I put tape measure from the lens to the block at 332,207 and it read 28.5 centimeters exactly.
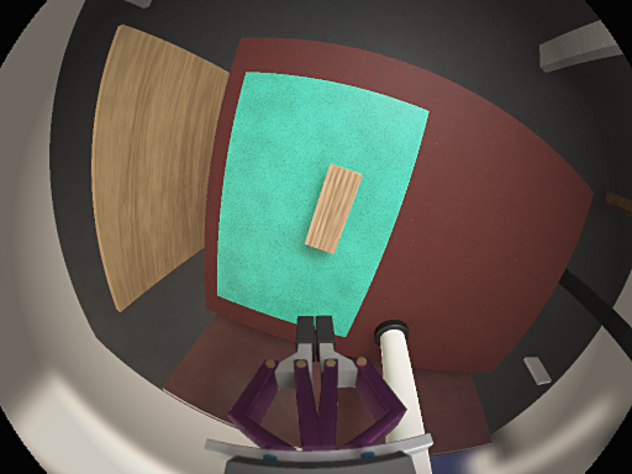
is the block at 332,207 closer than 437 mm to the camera Yes.
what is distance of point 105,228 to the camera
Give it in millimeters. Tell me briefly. It's 276 mm away.
